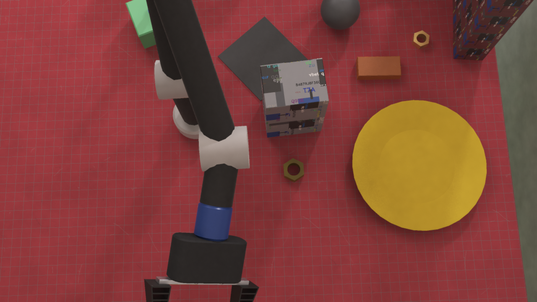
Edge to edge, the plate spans 0.214 metres.
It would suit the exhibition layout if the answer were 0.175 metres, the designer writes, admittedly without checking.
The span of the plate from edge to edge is 0.214 metres.
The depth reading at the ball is 1.025 metres.
